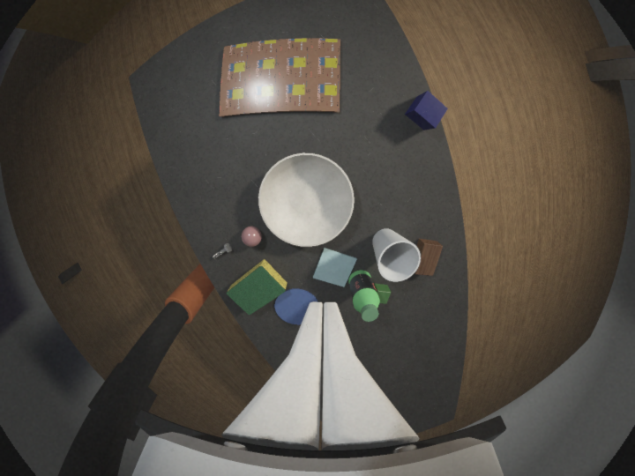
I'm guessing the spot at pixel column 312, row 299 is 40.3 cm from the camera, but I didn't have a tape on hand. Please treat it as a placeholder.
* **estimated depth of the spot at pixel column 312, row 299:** 50.2 cm
